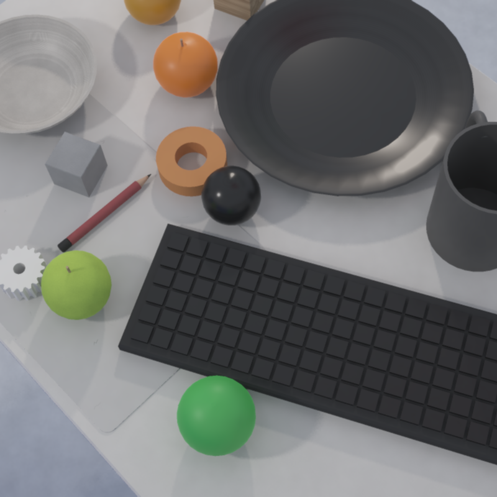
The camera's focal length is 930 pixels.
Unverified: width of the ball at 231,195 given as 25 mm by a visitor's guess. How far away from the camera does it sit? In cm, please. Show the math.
Physical size ≈ 5.5 cm
Opposite edges: (201, 195), (260, 195)
Size in the image = 260 - 201 = 59 px
Distance from the camera = focal length * physical size / size in the image = 930 * 5.5 / 59 = 86.7 cm
